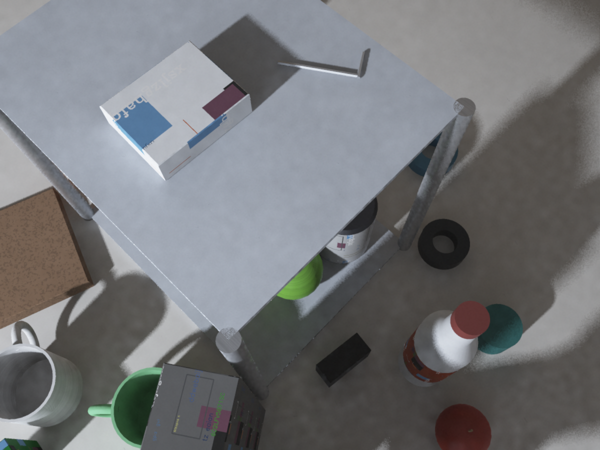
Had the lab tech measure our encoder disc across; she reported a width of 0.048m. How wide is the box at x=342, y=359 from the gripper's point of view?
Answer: approximately 0.028m
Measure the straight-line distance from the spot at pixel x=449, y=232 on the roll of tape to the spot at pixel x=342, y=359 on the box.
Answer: approximately 0.223m
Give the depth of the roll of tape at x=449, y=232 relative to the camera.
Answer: approximately 0.76m
